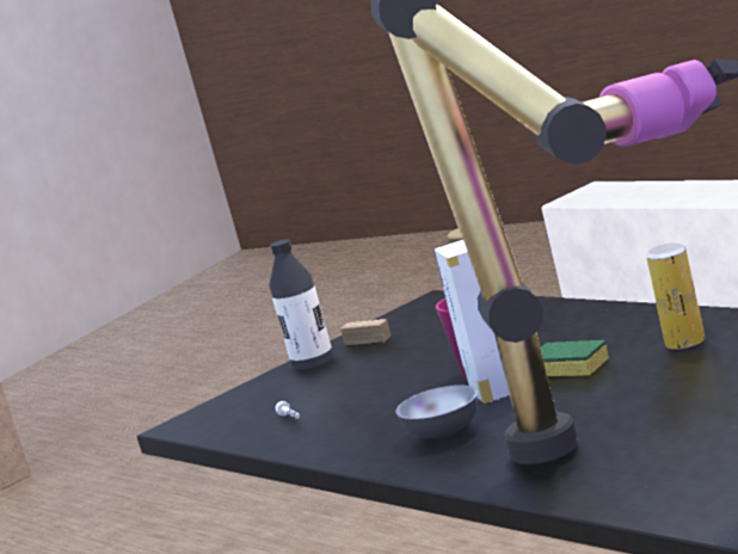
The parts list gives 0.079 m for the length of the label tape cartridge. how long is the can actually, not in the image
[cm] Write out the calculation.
Depth: about 214.1 cm
Opposite edges: (664, 244), (686, 349)
Size in the image = sqrt((686 - 664)^2 + (349 - 244)^2) = 107 px
Focal length: about 1660 px
Physical size = depth * size in the image / focal length = 214.1 * 107 / 1660 = 13.8 cm
